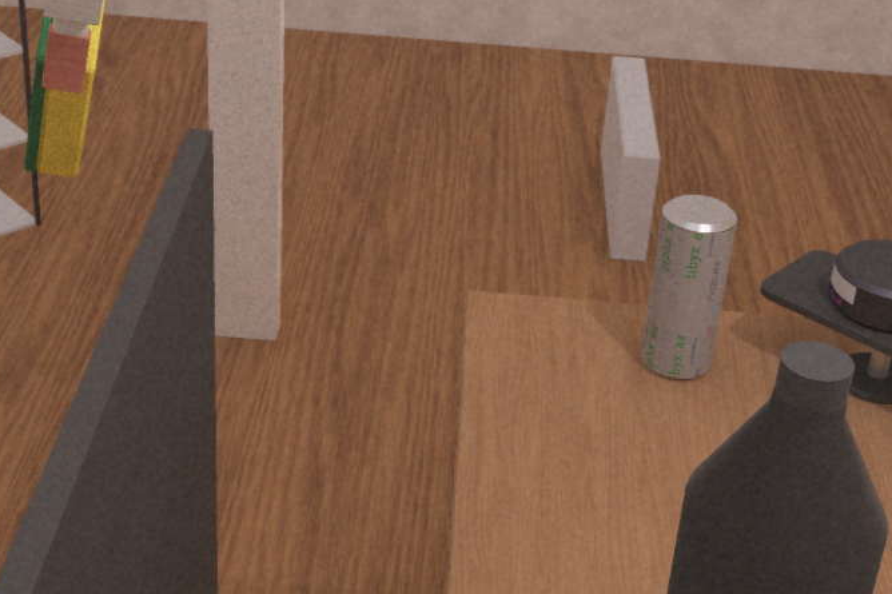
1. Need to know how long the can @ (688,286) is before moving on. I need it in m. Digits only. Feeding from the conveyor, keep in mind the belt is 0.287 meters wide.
0.139
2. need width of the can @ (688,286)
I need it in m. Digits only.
0.052
